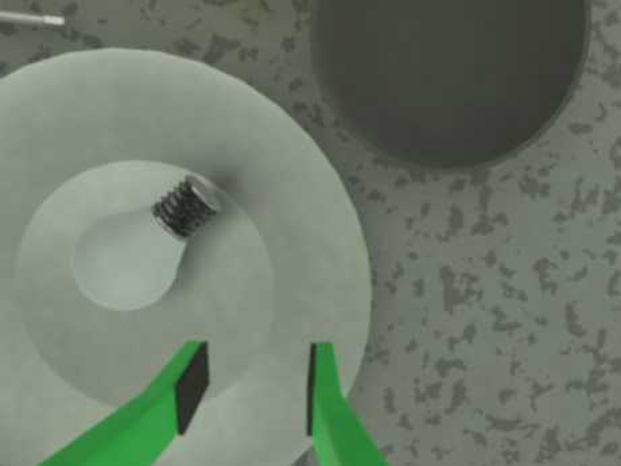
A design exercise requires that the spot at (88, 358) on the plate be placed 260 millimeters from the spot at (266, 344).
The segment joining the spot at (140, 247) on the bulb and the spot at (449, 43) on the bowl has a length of 199 millimeters.
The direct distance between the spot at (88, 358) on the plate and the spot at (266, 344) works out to 110 millimeters.
